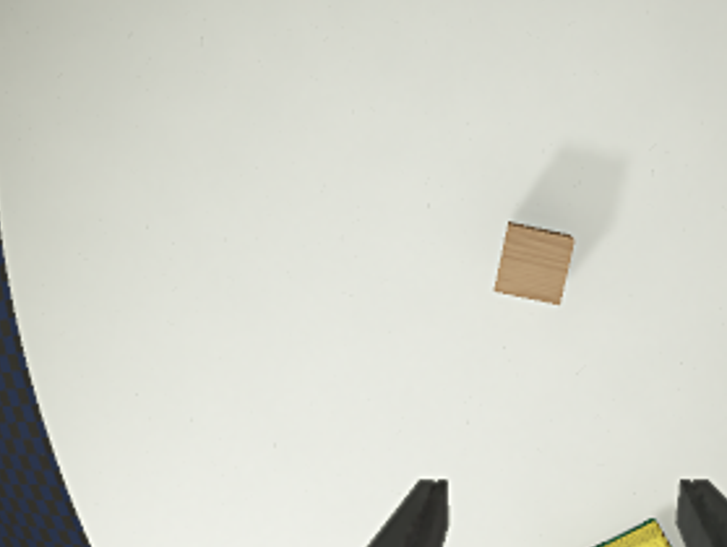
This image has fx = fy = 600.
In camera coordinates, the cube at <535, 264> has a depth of 38.1 cm.
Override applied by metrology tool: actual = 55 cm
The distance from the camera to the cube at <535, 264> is 55 cm.
